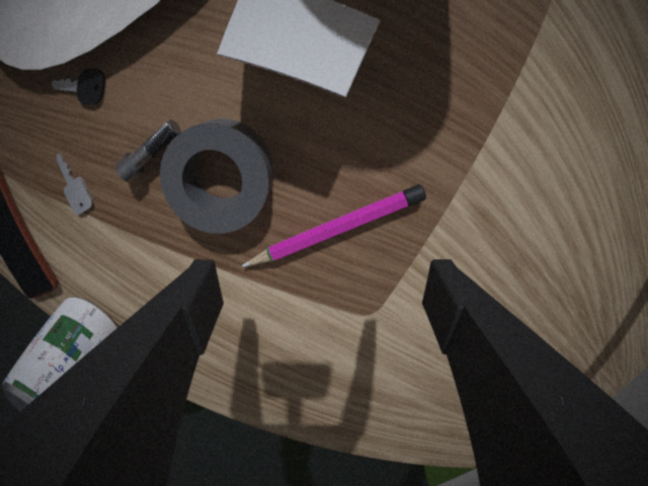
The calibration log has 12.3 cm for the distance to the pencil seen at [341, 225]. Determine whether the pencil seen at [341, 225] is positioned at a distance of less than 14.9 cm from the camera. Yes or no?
yes
